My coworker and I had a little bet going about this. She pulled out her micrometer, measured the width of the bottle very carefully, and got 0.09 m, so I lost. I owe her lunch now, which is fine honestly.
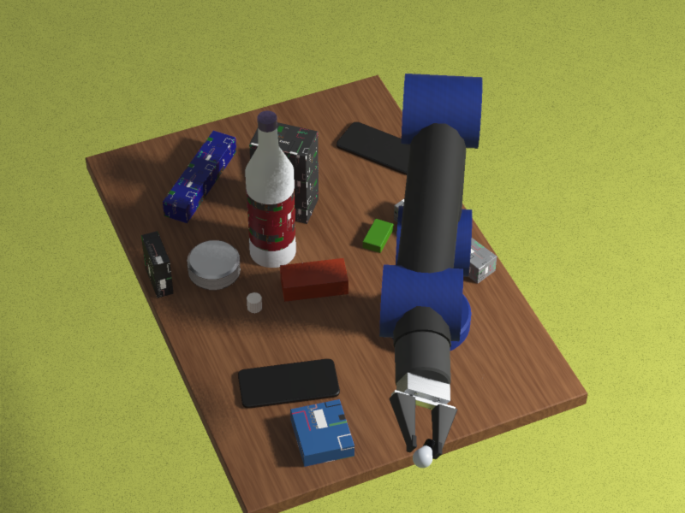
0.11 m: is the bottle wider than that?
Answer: no
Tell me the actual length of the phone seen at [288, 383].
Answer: 0.18 m
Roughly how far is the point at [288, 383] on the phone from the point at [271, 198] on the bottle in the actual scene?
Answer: 0.35 m
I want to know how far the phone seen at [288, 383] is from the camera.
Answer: 3.05 m
